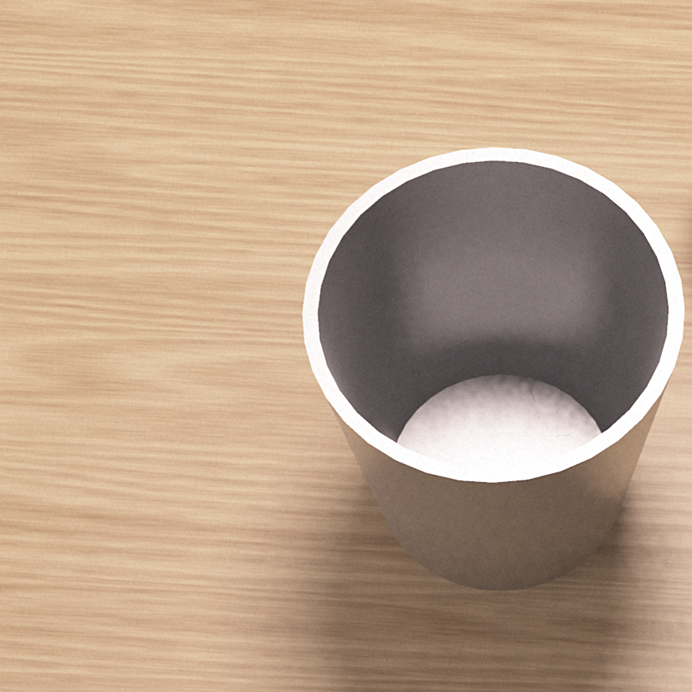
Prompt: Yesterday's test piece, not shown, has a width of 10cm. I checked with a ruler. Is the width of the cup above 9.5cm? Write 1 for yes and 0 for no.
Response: 0

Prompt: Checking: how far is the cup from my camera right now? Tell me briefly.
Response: It's roughly 84.3cm from the lens.

